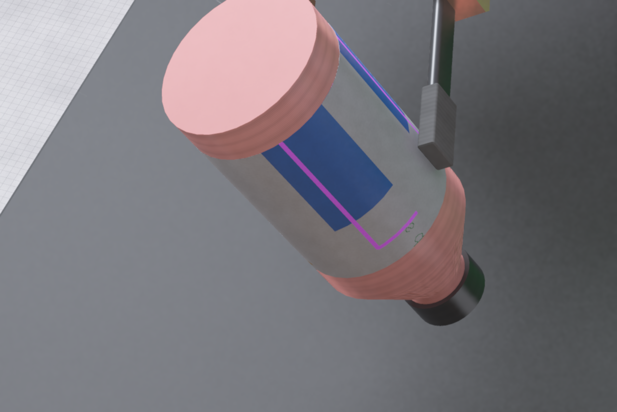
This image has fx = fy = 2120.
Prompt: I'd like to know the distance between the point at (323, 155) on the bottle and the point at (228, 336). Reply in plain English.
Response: Straight line: 0.26 m.

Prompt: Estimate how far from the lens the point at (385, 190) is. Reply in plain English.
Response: Depth: 0.74 m.

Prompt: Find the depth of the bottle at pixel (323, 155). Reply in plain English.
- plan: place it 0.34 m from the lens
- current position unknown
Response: Approximately 0.71 m.

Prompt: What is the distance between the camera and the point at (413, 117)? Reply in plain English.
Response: It's 1.06 m away.

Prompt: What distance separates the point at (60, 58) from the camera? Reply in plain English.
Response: Estimated at 2.19 m.

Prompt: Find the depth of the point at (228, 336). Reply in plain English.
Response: About 0.96 m from the camera.

